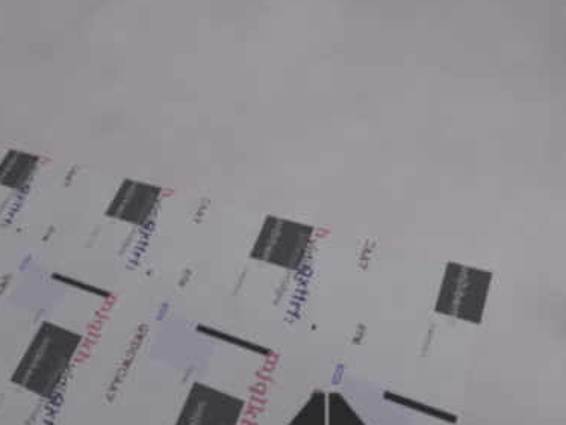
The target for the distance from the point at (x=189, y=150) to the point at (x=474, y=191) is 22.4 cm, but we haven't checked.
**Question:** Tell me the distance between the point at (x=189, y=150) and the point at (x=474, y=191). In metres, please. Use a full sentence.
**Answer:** The 3D distance between the point at (x=189, y=150) and the point at (x=474, y=191) comes to 0.144 m.

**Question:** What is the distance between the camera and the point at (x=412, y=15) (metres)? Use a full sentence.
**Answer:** Measured from the camera, the point at (x=412, y=15) is 0.264 m away.

